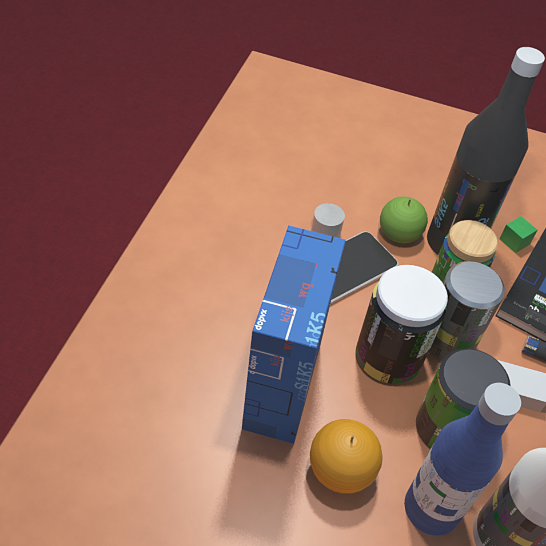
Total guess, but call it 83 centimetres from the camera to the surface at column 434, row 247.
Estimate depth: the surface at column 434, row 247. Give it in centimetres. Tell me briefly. Maybe 101.2 centimetres.
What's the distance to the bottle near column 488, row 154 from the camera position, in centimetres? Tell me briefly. Around 86.3 centimetres.
